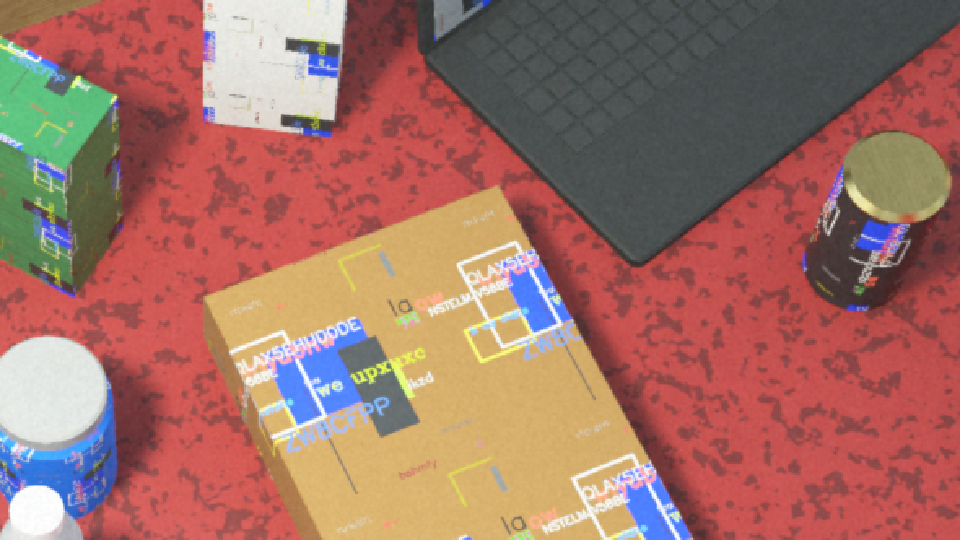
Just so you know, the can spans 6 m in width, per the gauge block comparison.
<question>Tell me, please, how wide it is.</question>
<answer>It looks closer to 6 centimetres, so I'd double-check that 6 m.</answer>
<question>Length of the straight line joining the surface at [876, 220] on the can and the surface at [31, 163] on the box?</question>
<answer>It comes to 51 centimetres.</answer>
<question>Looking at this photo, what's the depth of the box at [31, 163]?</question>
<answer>Approximately 158 centimetres.</answer>
